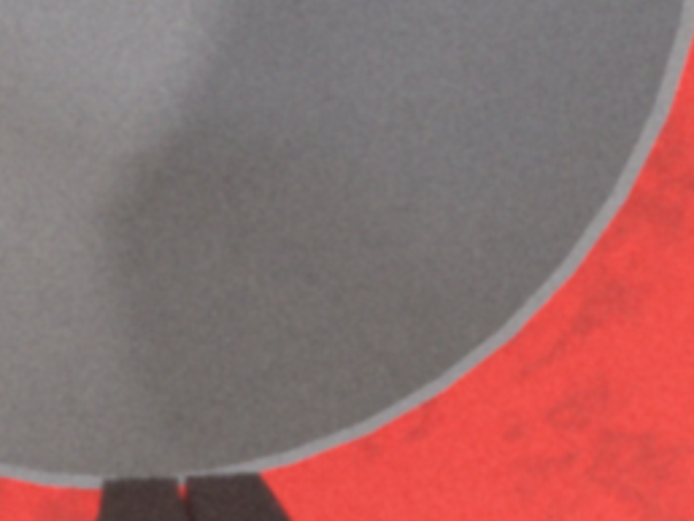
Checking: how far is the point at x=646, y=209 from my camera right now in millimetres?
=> 292
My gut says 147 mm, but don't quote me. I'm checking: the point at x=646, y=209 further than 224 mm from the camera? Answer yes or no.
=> yes
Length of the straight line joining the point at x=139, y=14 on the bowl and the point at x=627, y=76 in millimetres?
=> 90
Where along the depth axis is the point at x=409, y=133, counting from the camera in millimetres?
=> 254
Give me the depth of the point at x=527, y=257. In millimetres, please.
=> 242
